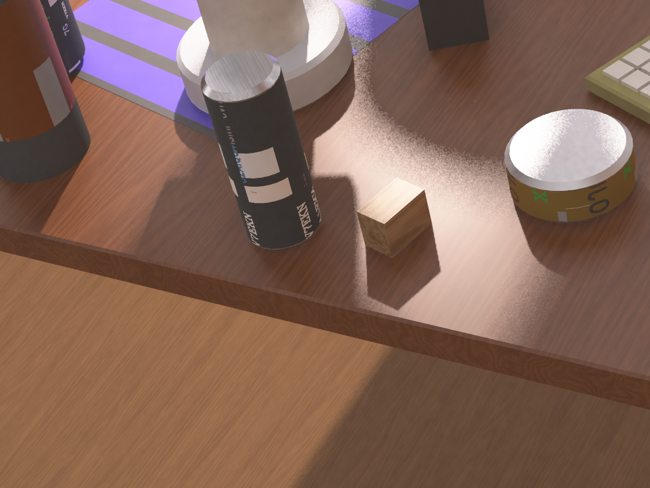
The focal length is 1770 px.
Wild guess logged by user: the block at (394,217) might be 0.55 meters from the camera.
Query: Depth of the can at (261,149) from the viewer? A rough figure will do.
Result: 1.14 meters.
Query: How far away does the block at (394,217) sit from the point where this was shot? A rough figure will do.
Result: 1.16 meters.
